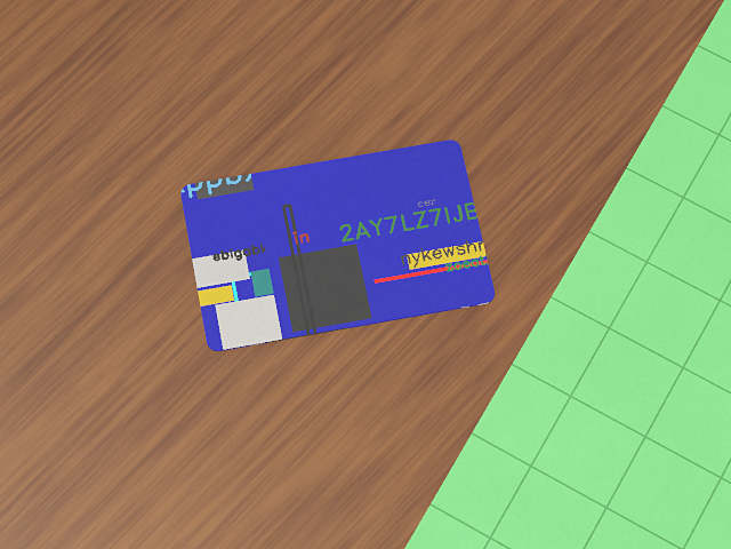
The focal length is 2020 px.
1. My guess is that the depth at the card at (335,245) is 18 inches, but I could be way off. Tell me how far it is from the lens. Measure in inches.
The camera is 23.7 inches from the card at (335,245).
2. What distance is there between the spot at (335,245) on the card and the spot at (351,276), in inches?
About 0.4 inches.
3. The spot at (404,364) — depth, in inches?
Looks like 23.2 inches.
